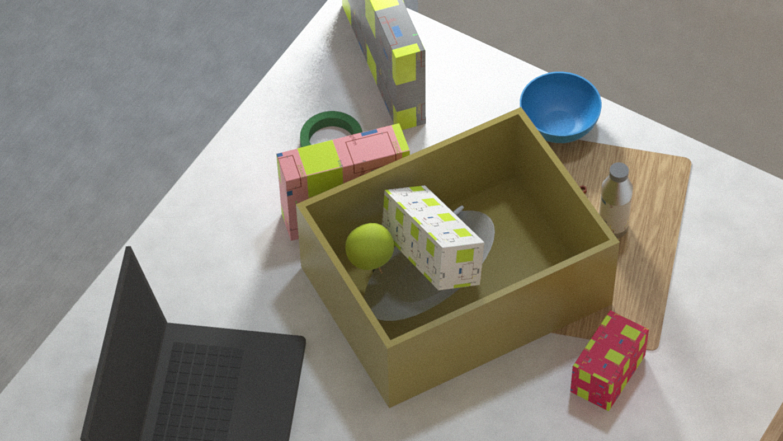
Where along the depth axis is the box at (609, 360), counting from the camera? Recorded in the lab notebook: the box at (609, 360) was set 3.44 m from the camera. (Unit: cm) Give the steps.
Depth ≈ 344.0 cm (as stated)
Answer: 344.0 cm
